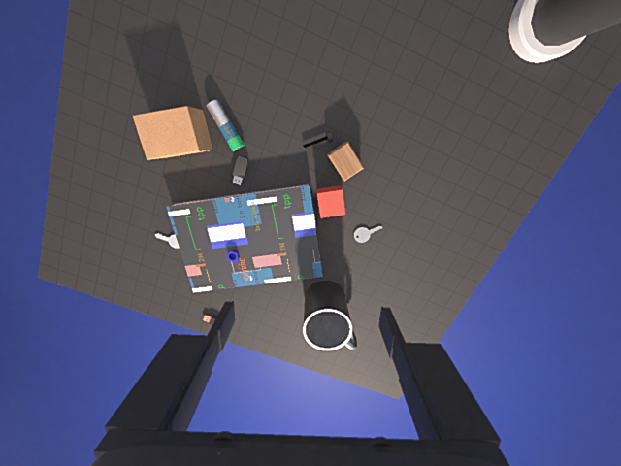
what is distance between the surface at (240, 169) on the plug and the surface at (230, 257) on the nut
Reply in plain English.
Around 0.132 meters.
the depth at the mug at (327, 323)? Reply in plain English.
Looks like 0.457 meters.
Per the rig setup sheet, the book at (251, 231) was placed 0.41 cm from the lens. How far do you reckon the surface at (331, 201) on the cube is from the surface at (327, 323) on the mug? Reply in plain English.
Roughly 0.208 meters in a straight line.
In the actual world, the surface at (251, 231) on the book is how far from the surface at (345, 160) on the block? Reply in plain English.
Around 0.169 meters.
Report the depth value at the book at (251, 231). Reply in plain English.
That 0.41 cm doesn't fit this picture. I'd estimate 0.408 meters.
